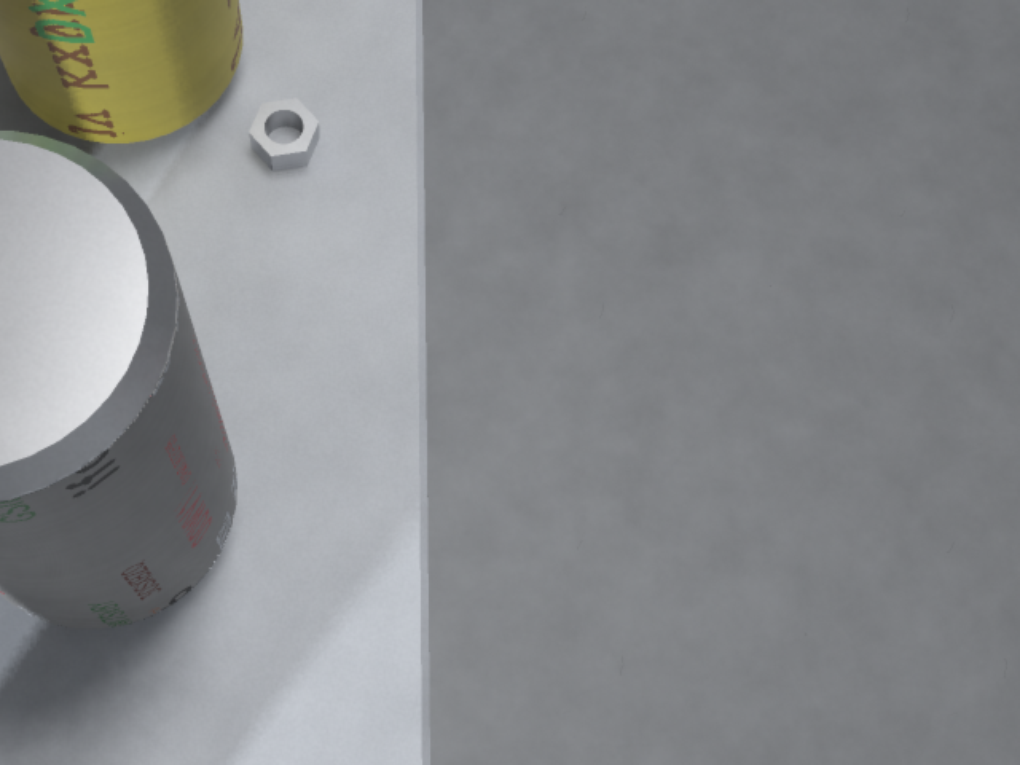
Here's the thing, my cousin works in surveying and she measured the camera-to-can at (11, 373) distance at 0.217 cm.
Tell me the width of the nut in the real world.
0.018 m
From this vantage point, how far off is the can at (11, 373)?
That 0.217 cm doesn't fit this picture. I'd estimate 0.217 m.
